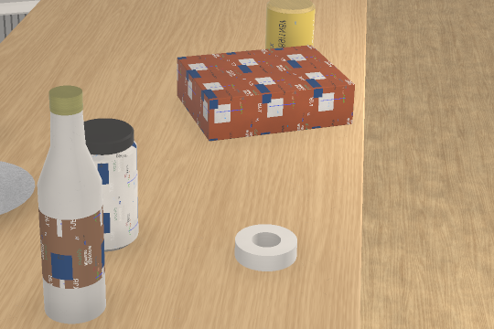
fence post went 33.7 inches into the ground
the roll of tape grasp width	2.6 inches
